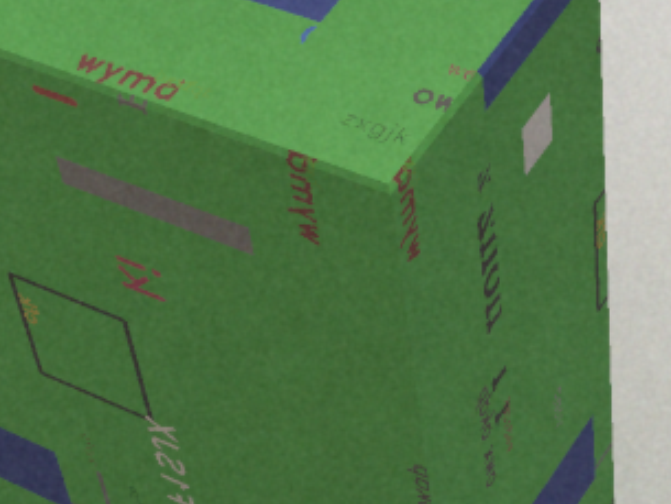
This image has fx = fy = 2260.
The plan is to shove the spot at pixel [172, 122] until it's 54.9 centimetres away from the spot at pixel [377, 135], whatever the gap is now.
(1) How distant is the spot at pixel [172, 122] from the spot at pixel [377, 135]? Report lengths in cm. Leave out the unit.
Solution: 2.8
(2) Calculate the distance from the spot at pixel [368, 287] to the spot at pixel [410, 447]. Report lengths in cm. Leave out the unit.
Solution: 3.2
